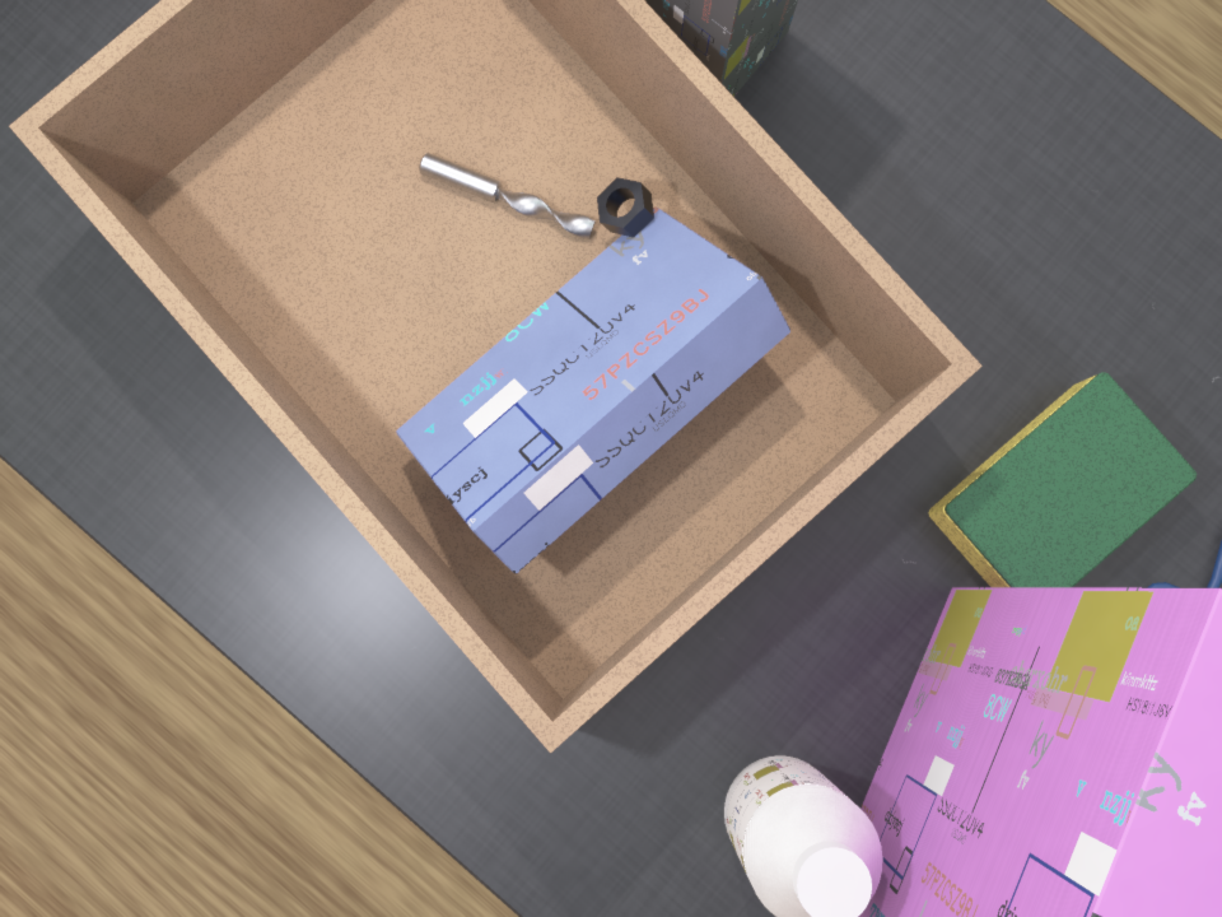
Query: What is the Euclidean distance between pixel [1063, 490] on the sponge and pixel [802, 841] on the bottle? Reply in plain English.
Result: Approximately 23.9 centimetres.
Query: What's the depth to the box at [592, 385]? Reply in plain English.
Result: Looks like 61.6 centimetres.
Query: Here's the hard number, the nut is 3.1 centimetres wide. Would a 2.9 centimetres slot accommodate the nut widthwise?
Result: no
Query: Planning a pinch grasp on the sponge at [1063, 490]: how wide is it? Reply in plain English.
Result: 8.2 centimetres wide.
